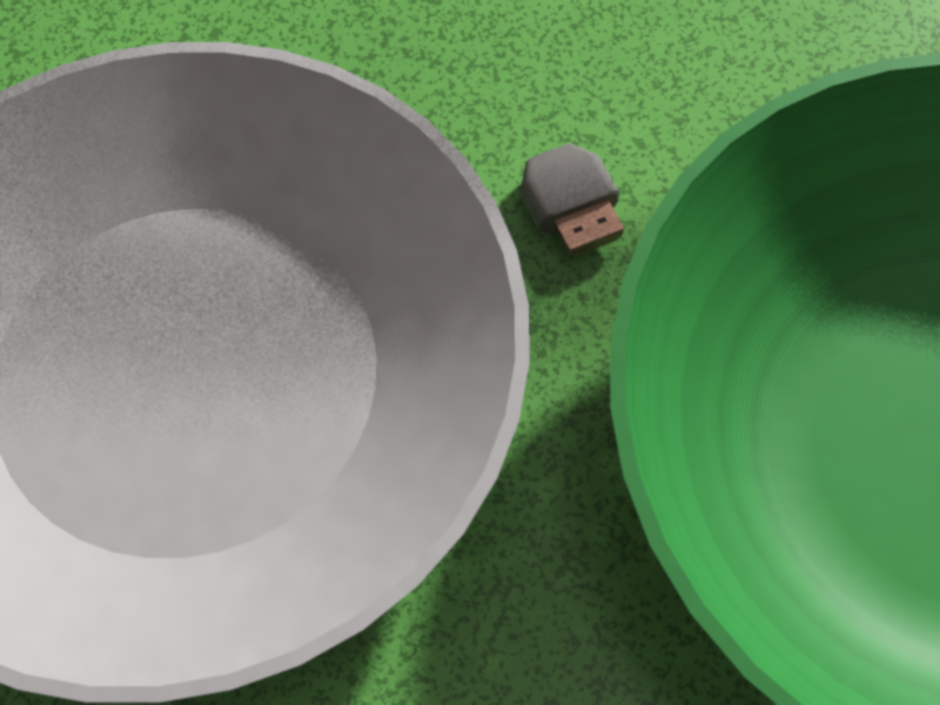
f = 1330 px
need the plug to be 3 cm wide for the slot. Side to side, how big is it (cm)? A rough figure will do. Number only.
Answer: 2
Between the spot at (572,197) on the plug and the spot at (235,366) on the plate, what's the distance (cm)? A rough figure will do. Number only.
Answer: 9
